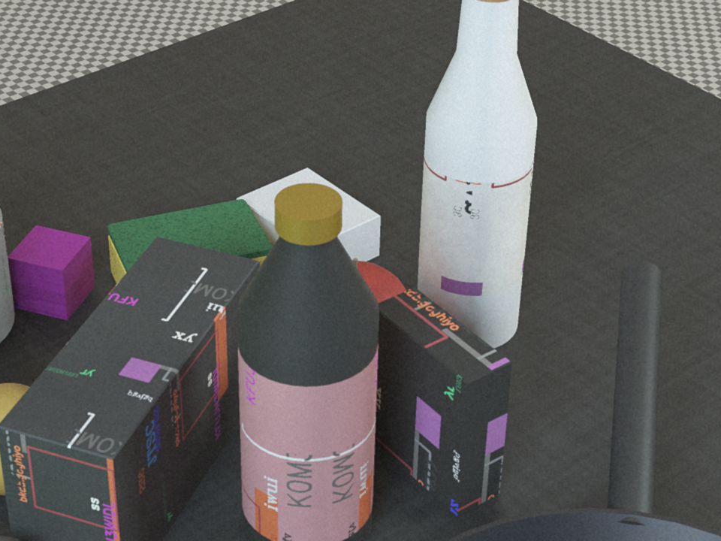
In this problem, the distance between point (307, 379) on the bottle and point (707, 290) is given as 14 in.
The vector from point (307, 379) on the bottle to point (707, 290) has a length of 14 in.
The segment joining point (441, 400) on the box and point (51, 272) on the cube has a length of 10.4 in.
